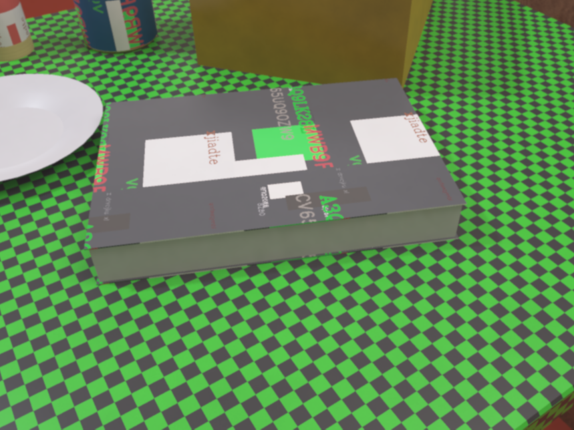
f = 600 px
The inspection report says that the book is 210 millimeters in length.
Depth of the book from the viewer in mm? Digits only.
355
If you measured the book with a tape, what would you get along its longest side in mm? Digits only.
210
